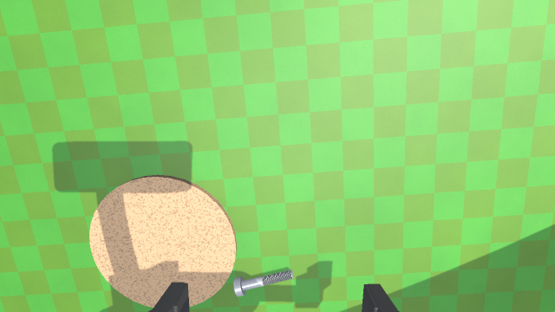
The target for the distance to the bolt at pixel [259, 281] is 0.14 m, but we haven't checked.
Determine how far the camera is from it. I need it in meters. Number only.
0.186
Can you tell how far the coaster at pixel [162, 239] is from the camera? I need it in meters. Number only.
0.185
